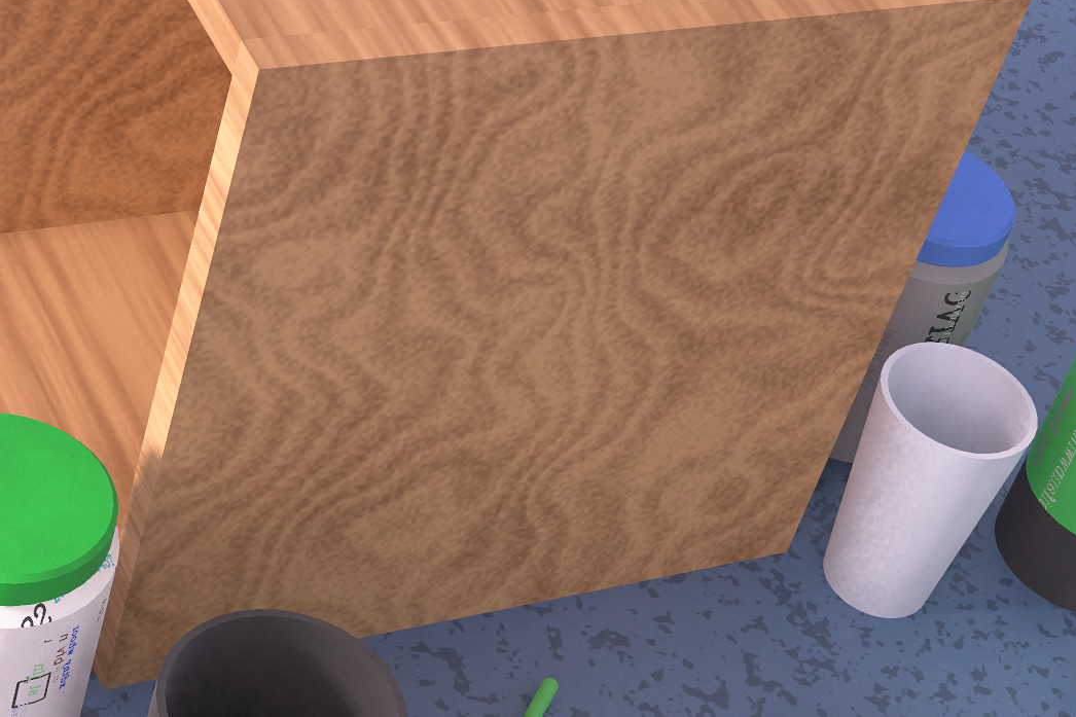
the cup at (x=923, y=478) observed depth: 4.1 feet
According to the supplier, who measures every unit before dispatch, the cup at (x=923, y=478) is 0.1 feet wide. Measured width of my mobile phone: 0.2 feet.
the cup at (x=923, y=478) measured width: 0.1 feet
